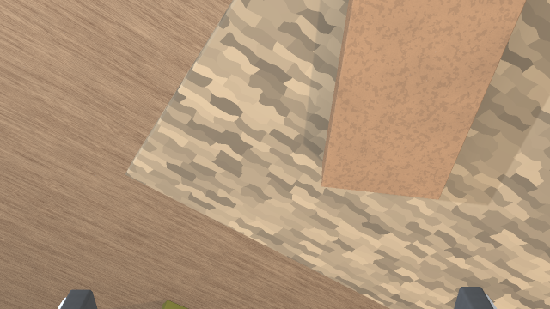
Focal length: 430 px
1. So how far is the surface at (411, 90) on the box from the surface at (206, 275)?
Roughly 160 centimetres in a straight line.
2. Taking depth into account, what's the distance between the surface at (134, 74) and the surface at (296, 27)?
approx 91.5 centimetres
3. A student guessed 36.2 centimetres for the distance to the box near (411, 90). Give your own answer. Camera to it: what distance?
34.2 centimetres from the camera.
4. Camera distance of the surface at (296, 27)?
The camera is 35.7 centimetres from the surface at (296, 27).
